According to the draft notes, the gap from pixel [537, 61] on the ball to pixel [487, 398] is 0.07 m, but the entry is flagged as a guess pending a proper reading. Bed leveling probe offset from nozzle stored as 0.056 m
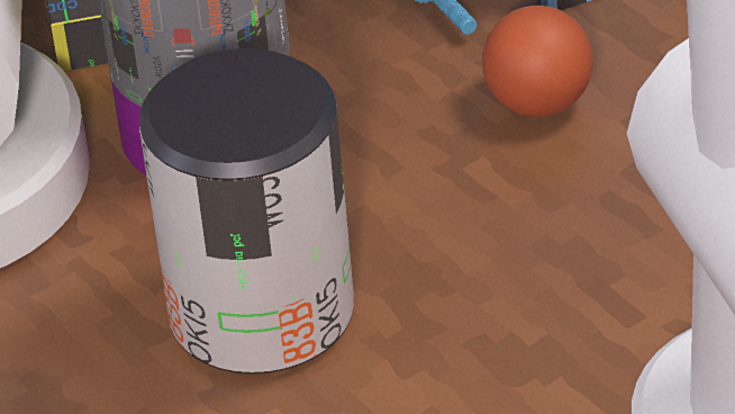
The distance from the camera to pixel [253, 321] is 1.07 m.
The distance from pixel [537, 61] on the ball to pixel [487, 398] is 0.16 m.
